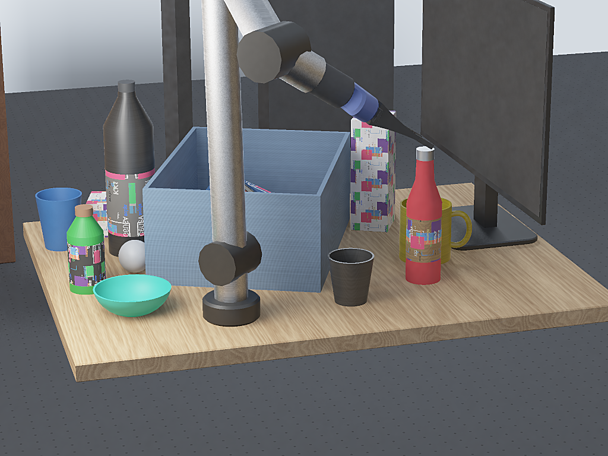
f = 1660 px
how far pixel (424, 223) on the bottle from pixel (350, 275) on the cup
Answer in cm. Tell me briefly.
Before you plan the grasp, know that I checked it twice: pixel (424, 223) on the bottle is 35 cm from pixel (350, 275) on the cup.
35 cm
